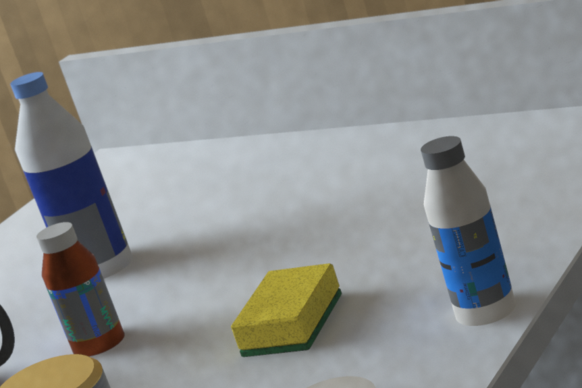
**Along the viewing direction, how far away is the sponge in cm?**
It's roughly 118.4 centimetres from the lens.

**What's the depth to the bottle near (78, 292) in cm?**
The depth is 125.1 centimetres.

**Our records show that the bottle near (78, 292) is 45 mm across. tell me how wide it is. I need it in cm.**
The stated value is 4.5 centimetres.

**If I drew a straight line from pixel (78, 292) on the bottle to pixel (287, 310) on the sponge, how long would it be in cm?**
It comes to 18.9 centimetres.

